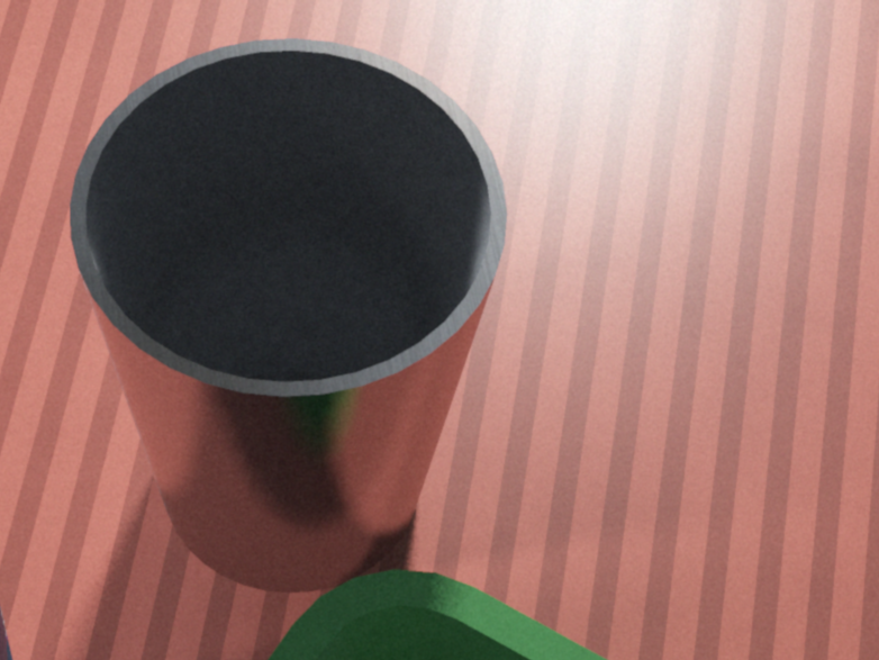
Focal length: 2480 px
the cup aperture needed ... 77 millimetres
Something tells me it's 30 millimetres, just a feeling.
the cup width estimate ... 77 millimetres
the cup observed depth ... 529 millimetres
